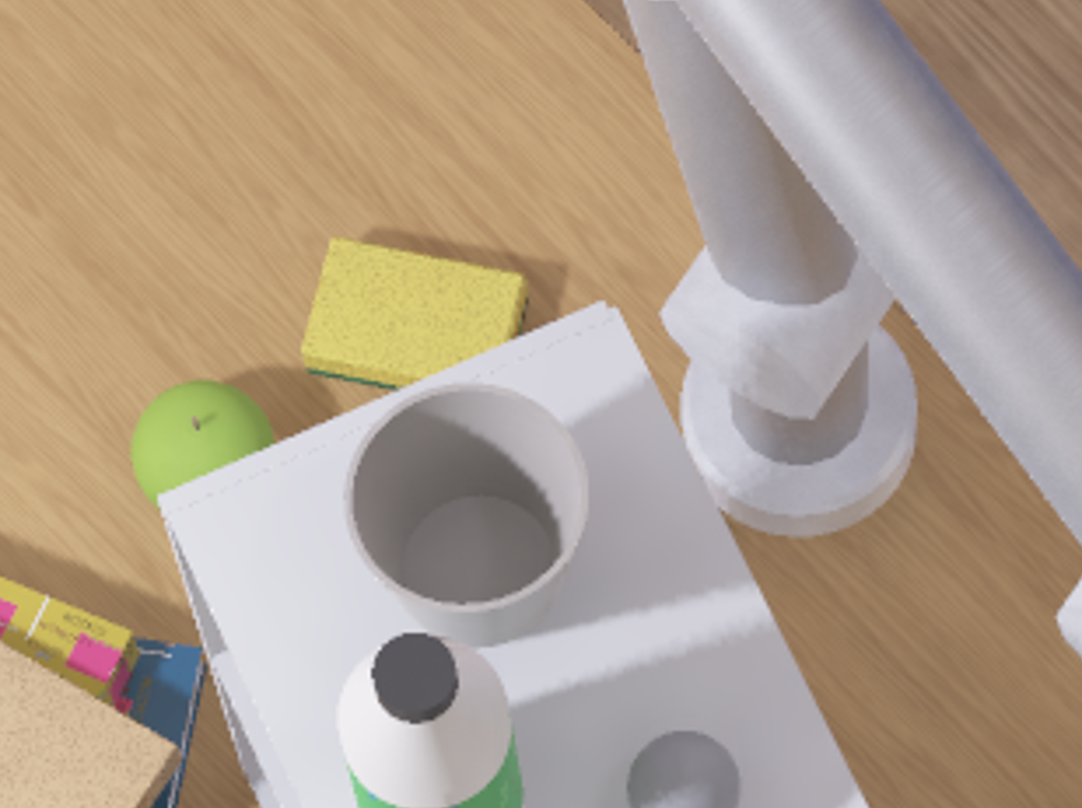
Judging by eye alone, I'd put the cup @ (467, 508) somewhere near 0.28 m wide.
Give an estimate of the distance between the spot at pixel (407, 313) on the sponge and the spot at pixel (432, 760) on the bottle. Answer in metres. Approximately 0.57 m.
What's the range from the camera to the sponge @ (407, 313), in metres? Approximately 2.68 m.
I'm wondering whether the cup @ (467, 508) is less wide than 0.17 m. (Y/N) Y
